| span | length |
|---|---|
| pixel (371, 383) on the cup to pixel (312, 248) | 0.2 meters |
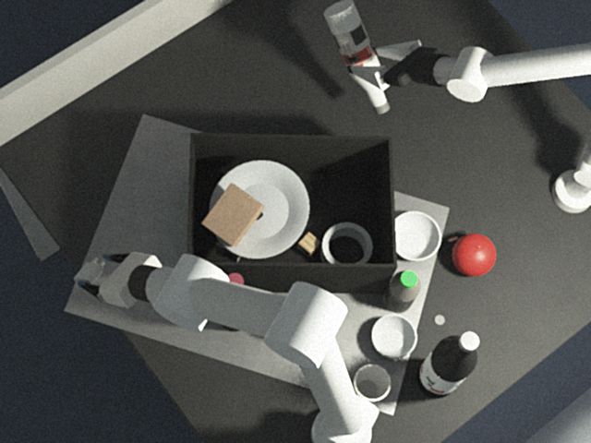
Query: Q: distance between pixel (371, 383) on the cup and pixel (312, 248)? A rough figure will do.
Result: 0.2 meters
